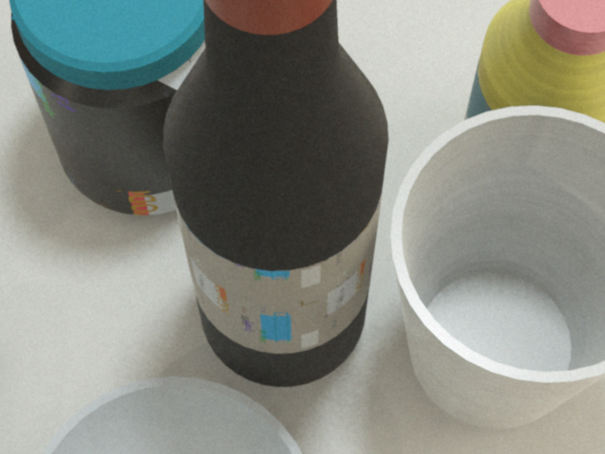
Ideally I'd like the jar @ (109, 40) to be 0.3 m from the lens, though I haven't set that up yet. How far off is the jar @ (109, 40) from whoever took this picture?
0.399 m

